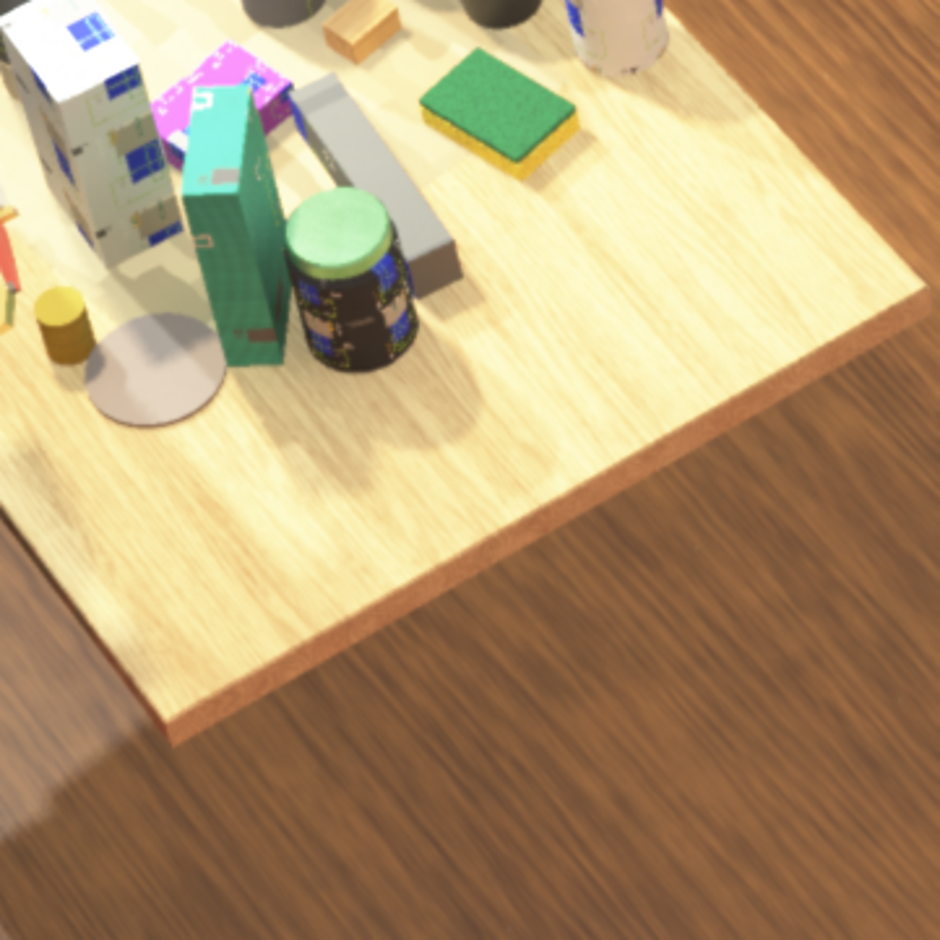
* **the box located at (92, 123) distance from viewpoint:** 4.57 meters
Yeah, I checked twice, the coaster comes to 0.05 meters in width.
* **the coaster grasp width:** 0.05 meters
